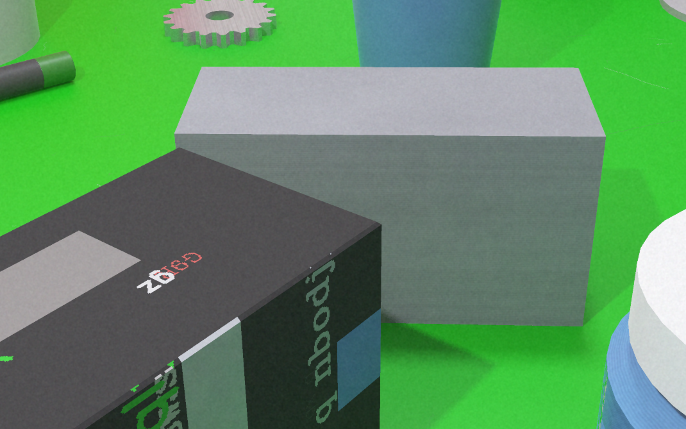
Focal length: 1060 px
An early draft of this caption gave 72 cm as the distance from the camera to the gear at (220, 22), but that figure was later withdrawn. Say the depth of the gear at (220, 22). 54.5 cm
